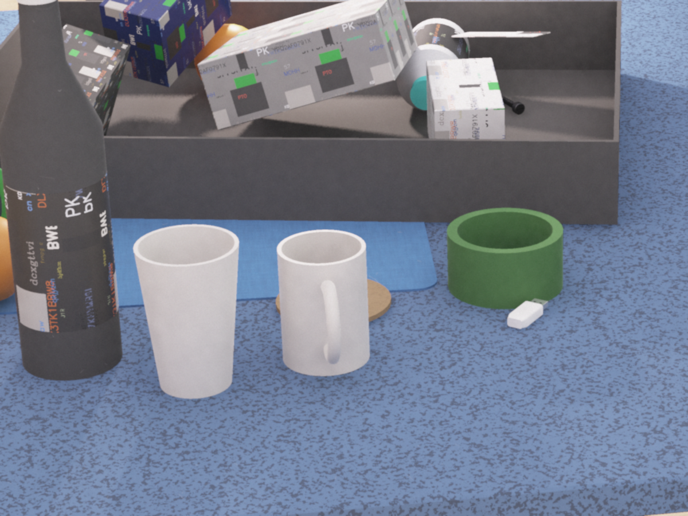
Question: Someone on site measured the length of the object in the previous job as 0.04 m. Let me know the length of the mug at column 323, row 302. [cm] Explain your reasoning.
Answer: Distance ≈ 163.4 cm
Opposite edges: (320, 230), (328, 375)
Apparent size = √((328 - 320)² + (375 - 230)²) = 145 px
Focal length ≈ 2190 px
Actual size = distance × apparent size / focal length = 163.4 × 145 / 2190 = 10.8 cm
